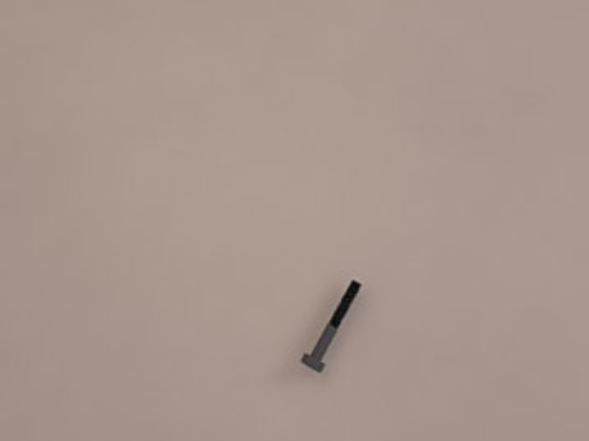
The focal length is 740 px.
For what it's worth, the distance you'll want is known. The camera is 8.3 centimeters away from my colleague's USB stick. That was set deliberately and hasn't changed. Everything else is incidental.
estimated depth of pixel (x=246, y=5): 29 centimeters
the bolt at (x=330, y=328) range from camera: 23.6 centimeters
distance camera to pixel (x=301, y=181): 26.1 centimeters
